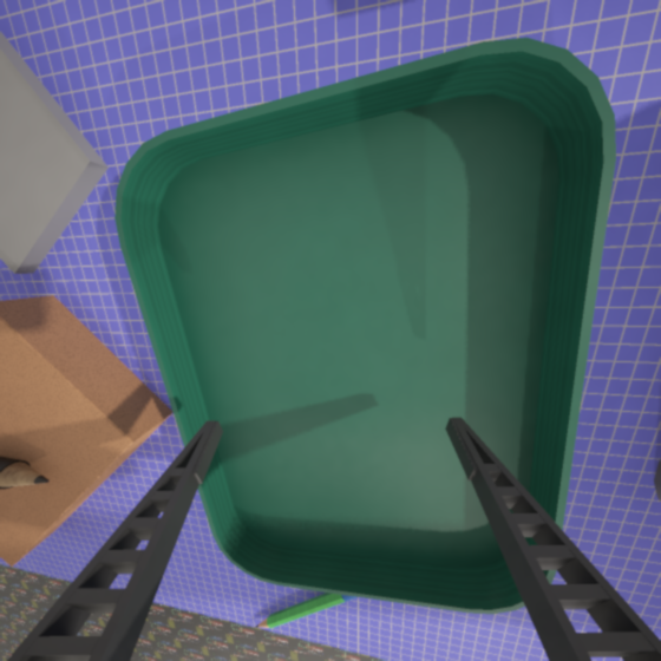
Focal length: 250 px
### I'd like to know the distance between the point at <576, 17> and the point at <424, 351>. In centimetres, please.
14.6

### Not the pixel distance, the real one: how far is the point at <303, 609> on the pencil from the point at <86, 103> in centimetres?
38.9

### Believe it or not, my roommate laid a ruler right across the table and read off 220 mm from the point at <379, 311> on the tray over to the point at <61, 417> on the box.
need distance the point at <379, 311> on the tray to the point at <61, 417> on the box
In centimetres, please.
22

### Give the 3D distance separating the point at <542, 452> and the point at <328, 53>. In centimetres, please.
23.2

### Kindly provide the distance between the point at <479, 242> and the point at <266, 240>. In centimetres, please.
11.3

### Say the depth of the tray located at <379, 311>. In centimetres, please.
14

